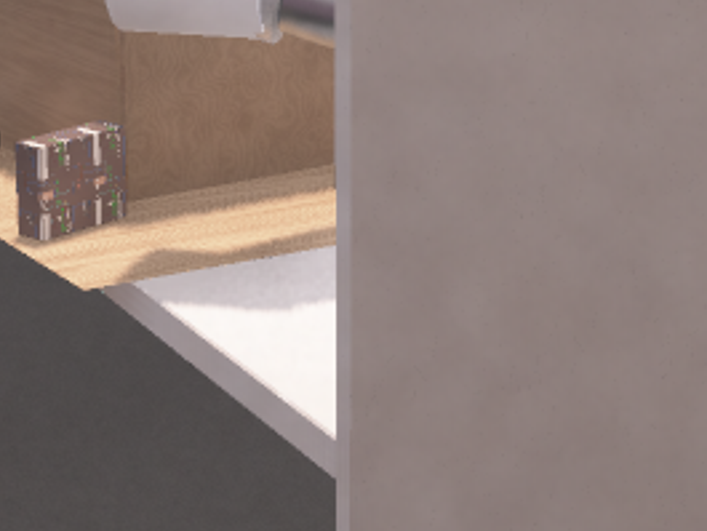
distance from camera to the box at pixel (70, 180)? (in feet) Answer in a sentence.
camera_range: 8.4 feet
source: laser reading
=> The box at pixel (70, 180) sits 8.4 feet from the camera.
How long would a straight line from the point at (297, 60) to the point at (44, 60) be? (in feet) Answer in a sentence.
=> Between the point at (297, 60) and the point at (44, 60), the distance is 0.9 feet.
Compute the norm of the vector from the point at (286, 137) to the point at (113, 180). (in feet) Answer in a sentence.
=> The vector from the point at (286, 137) to the point at (113, 180) has a length of 0.8 feet.
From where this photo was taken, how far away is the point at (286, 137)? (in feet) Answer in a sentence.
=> The camera is separated from the point at (286, 137) by 9.1 feet.
